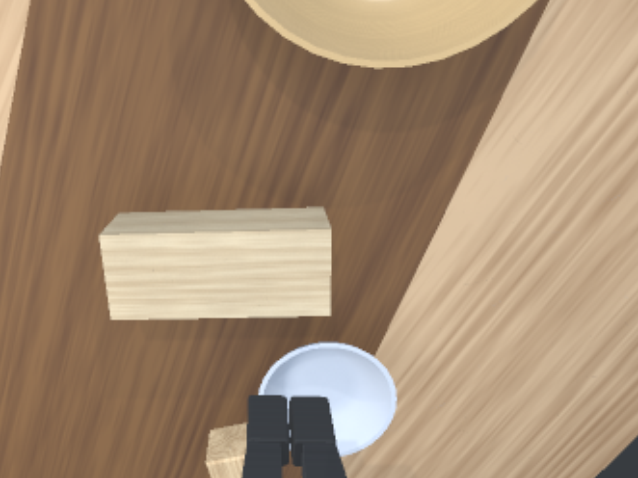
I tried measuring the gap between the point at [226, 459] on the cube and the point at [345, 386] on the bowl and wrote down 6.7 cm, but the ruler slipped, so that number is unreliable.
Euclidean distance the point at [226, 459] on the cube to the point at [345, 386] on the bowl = 8.7 cm
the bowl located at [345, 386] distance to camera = 32.9 cm
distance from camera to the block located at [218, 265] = 25.5 cm
